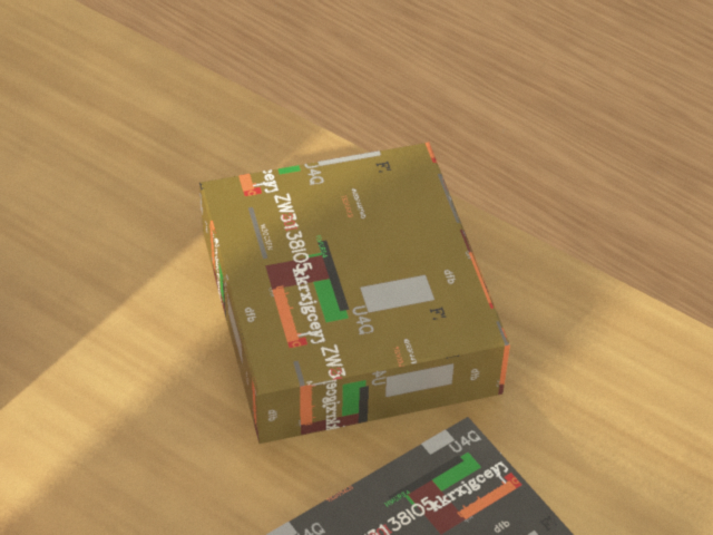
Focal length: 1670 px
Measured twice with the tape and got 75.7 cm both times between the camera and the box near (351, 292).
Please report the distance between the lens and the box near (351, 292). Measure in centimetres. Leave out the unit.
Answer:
75.7
